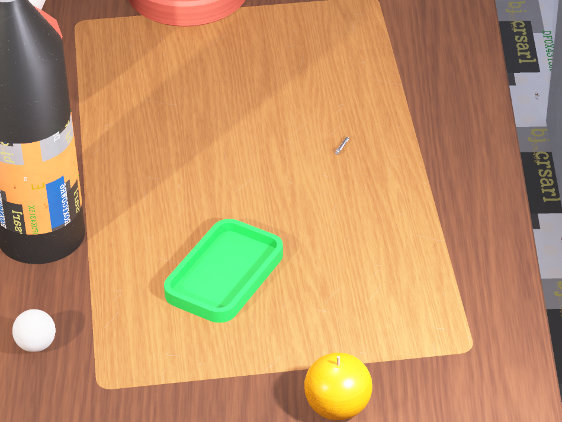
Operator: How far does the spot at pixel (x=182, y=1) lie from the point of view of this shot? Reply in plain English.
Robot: The camera is 206 cm from the spot at pixel (x=182, y=1).
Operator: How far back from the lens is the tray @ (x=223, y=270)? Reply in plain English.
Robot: It's about 178 cm away.
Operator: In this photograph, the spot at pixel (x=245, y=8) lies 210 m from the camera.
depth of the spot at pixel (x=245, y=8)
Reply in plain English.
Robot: Roughly 211 cm. The 210 m figure must have the wrong number or unit.
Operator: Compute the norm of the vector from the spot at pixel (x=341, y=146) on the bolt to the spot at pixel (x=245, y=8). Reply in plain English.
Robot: Just about 28 cm.
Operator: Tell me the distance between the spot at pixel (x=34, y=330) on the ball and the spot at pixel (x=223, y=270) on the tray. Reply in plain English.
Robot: The distance is about 20 cm.
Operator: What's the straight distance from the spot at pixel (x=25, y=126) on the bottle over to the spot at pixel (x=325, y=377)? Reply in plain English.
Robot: The distance is about 36 cm.
